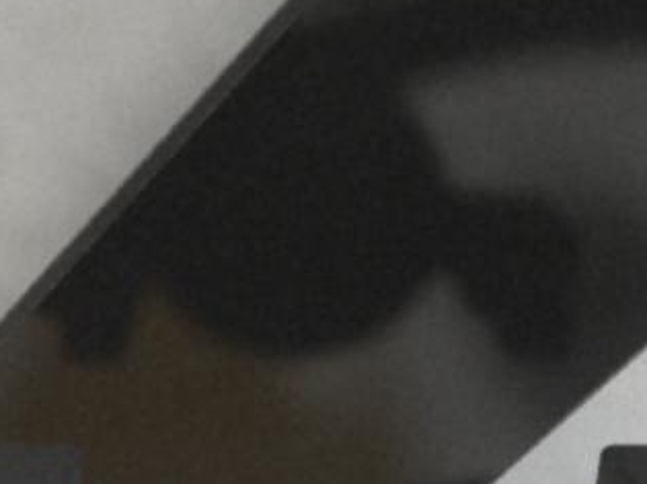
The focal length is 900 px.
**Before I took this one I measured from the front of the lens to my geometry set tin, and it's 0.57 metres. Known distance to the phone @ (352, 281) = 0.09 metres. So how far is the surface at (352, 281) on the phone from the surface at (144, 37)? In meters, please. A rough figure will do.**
It comes to 0.03 metres.

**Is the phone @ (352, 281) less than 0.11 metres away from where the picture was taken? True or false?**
true

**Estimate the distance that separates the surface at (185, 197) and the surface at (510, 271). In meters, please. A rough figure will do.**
It comes to 0.03 metres.

